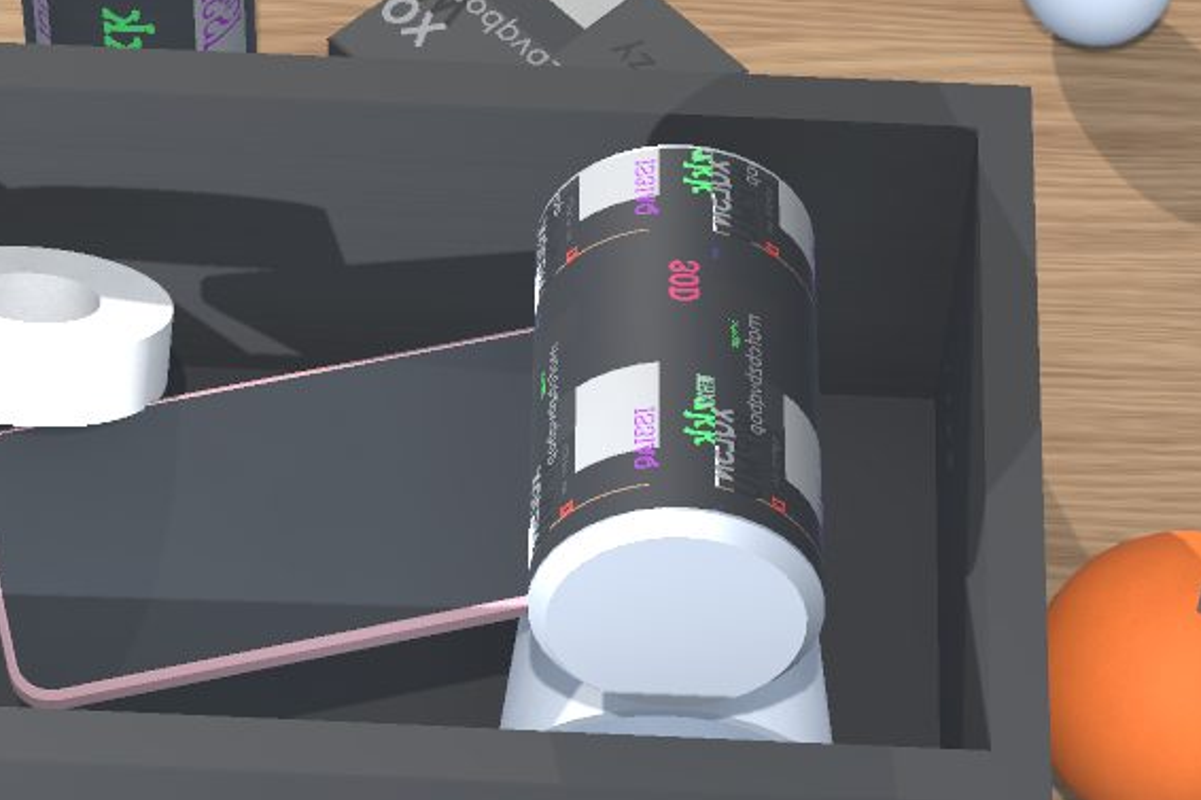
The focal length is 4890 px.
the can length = 133 mm.
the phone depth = 1148 mm.
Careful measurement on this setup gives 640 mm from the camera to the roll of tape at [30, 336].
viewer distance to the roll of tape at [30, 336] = 640 mm.
